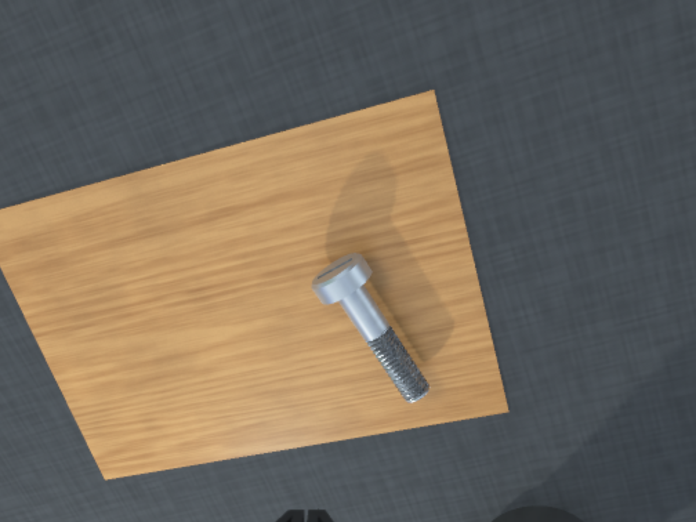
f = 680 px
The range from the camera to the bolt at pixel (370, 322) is 17 inches.
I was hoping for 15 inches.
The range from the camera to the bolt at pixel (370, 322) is 17 inches.
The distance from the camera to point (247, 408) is 20 inches.
